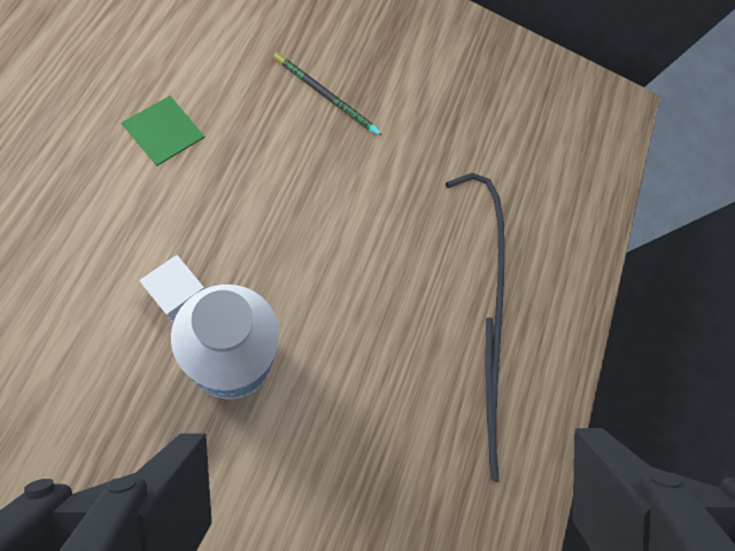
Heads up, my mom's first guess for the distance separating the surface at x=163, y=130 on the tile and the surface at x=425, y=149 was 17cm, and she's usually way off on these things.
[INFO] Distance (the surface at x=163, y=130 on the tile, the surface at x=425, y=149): 23.7cm
